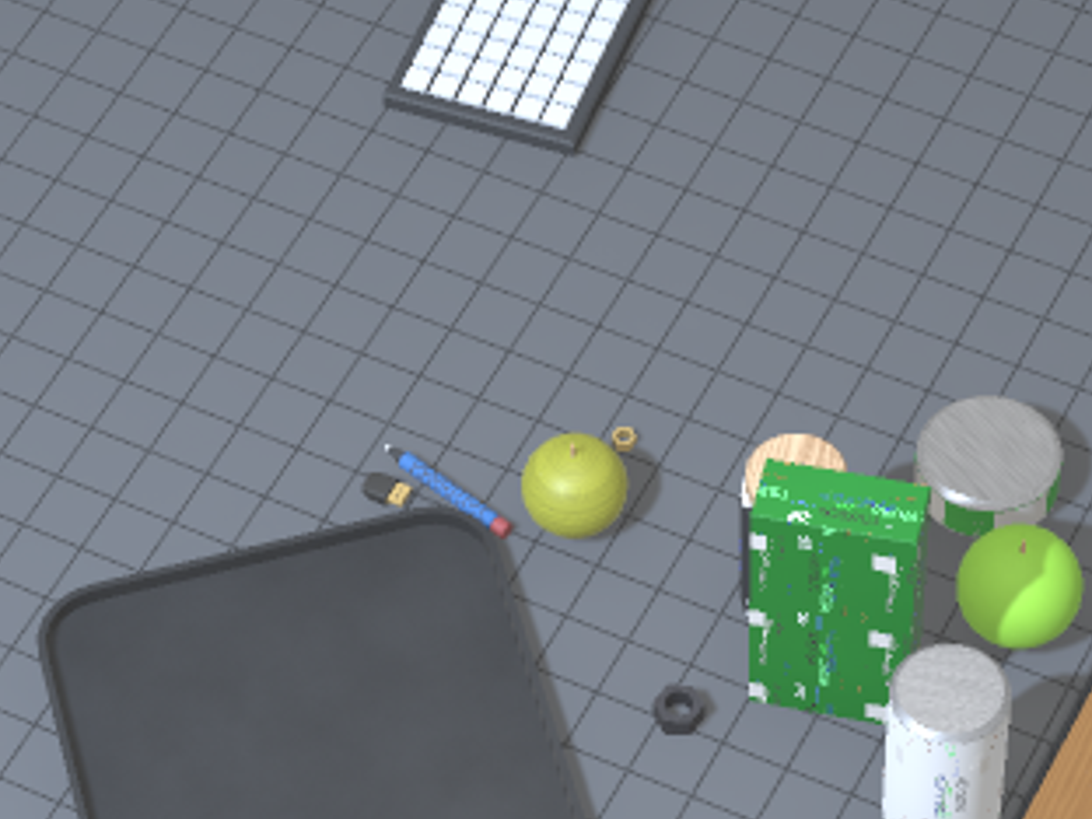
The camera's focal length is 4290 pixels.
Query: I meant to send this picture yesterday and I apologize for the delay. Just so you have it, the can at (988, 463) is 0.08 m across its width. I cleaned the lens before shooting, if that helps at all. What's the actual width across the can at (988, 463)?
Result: 0.08 m
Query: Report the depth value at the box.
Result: 2.32 m
